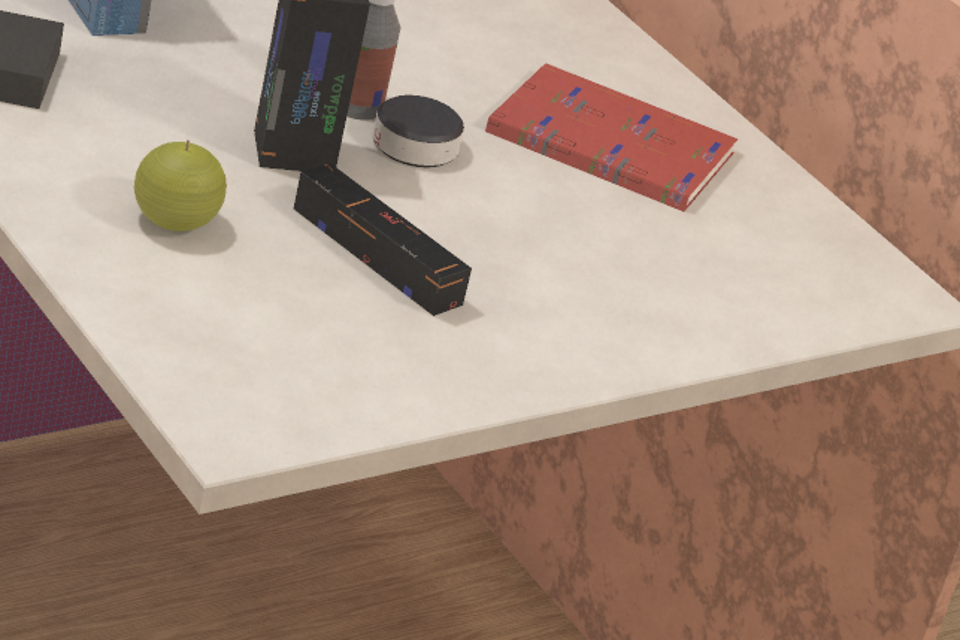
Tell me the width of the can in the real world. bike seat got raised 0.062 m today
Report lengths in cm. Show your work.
Distance from the camera ~ 270.9 cm
Endpoints: (375, 120), (460, 141)
Size in the image = sqrt((460 - 375)**2 + (141 - 120)**2) = 88 px
Focal length ~ 2830 px
Physical size = distance from the camera * size in the image / focal length = 270.9 * 88 / 2830 = 8.4 cm
